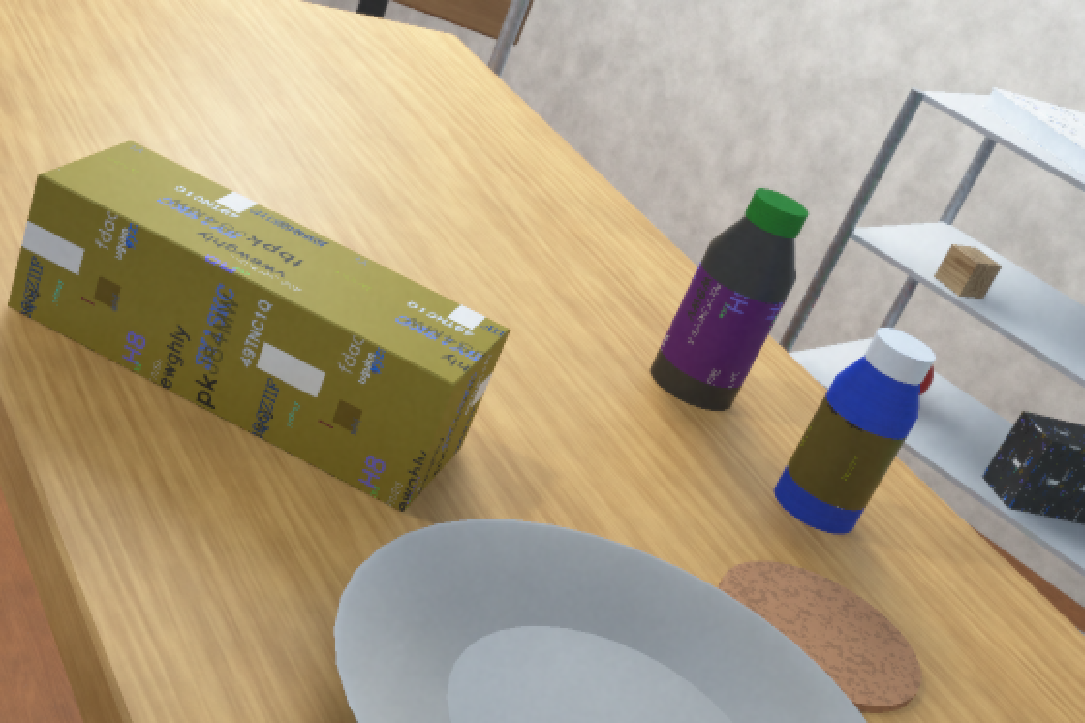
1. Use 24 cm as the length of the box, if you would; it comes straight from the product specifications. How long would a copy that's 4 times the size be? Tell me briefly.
Going by the figure you gave, it's 96 cm.
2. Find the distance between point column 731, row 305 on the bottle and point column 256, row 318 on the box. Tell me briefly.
I get 33.3 cm.
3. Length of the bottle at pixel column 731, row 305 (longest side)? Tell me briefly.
It's 13.8 cm long.
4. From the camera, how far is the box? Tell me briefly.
Depth: 72.4 cm.
